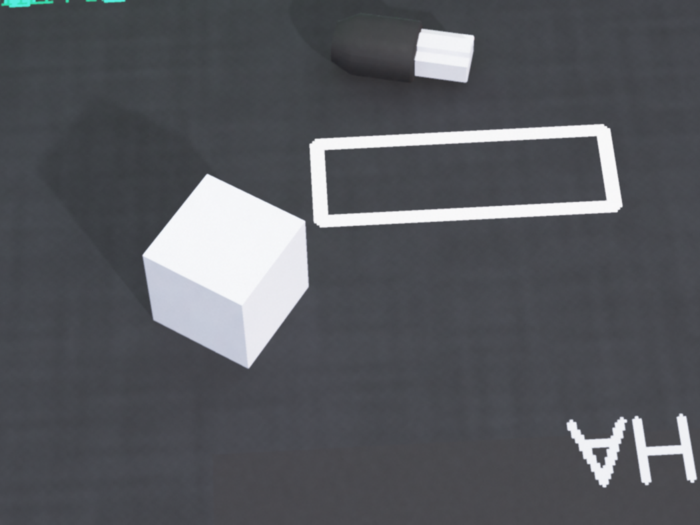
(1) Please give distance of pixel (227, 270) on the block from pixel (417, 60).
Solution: 9.9 cm
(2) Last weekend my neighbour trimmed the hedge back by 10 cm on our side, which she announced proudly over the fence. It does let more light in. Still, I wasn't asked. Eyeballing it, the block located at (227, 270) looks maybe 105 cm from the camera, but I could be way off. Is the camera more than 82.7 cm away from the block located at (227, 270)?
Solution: no
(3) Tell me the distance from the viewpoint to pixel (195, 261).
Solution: 51.1 cm
